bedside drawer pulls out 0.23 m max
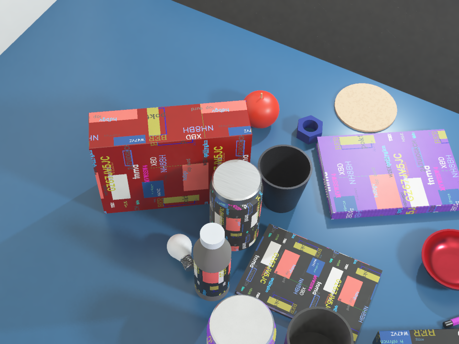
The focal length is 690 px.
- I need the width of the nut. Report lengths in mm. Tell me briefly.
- I'd say 38 mm.
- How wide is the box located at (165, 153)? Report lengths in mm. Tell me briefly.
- Maybe 210 mm.
